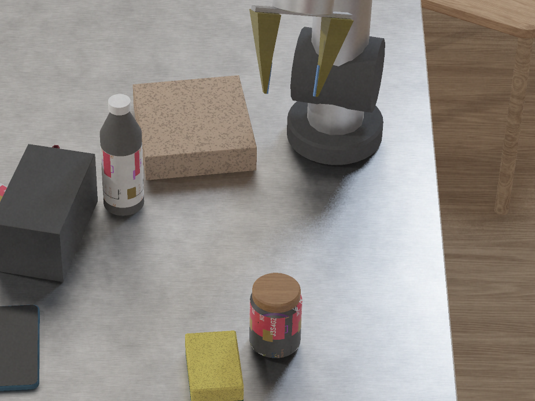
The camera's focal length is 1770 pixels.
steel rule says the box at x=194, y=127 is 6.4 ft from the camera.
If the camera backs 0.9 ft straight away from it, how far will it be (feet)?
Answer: 7.3 ft
